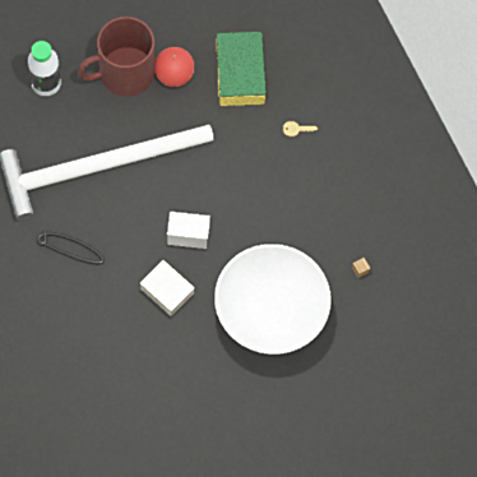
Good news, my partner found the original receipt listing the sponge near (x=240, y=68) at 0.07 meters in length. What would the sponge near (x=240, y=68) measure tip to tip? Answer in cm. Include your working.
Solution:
Physical size ≈ 7.0 cm (from the question)
There's nothing to calculate: the length is 7.0 cm.
